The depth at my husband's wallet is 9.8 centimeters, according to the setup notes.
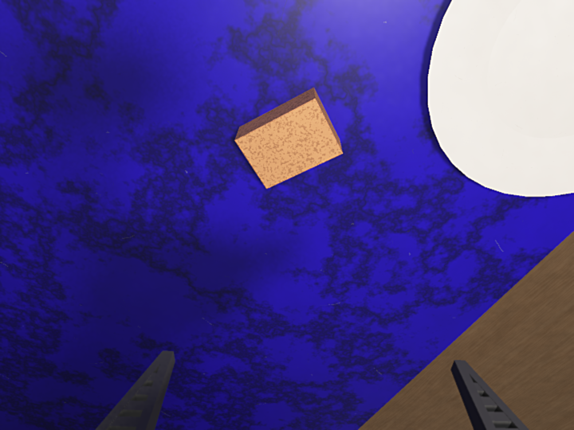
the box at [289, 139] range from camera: 33.6 centimeters
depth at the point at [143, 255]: 46.5 centimeters
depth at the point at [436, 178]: 39.3 centimeters
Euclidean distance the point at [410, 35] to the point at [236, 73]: 15.4 centimeters
